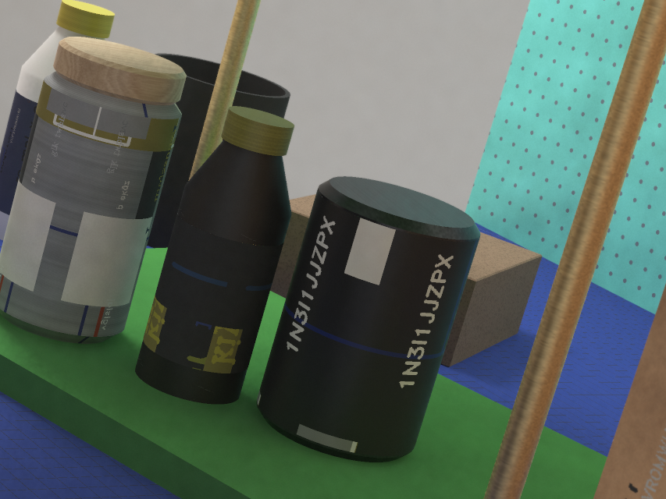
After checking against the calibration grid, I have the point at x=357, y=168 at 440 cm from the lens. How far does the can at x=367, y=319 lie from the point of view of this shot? That's 79.1 cm.
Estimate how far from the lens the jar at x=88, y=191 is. 83.1 cm from the camera.
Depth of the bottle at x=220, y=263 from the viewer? It's 81 cm away.
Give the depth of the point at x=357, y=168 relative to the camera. That's 440 cm.
